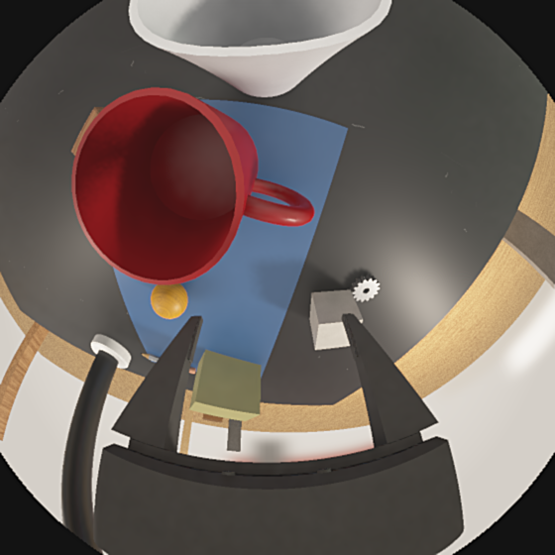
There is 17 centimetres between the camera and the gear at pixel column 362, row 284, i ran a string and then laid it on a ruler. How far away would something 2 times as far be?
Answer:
34 centimetres
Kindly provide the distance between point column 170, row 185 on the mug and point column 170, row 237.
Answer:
4 centimetres
